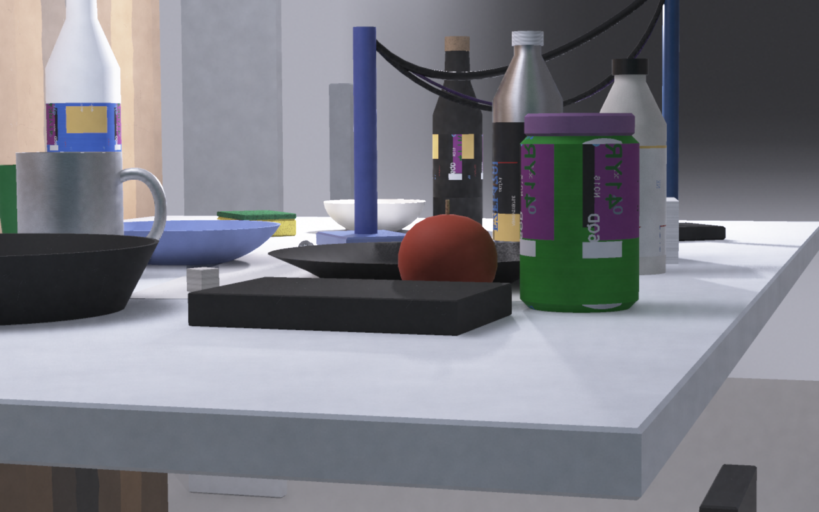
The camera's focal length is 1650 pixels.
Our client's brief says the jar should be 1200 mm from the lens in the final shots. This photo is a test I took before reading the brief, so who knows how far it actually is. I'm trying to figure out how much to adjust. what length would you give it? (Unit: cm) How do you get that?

Distance from the camera ≈ 107.1 cm
Endpoints: (579, 112), (579, 312)
Size in pixels = 312 - 112 = 200 px
True size = distance from the camera · size in pixels / focal length = 107.1 · 200 / 1650 = 13.0 cm
